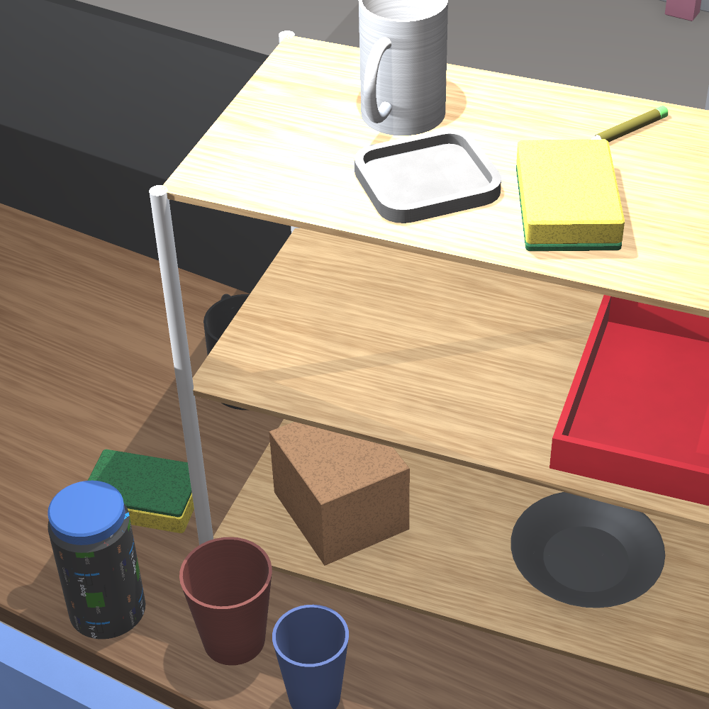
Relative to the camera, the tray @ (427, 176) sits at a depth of 116.2 cm.
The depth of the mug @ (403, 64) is 116.6 cm.
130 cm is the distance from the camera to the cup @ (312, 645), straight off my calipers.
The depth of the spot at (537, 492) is 148 cm.
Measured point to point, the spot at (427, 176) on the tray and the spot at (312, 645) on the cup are 43.7 cm apart.
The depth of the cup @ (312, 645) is 130 cm.
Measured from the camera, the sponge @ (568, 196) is 108.6 cm away.
